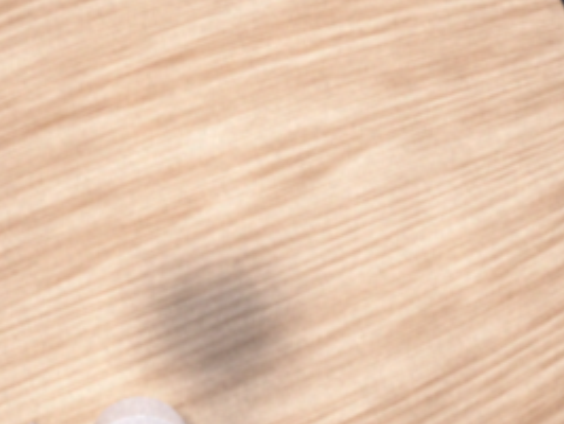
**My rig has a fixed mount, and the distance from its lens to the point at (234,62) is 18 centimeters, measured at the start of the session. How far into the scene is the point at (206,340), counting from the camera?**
About 16.9 centimeters.

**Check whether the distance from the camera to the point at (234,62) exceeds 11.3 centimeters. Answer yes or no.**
Yes.

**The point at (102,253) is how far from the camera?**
About 16.3 centimeters.

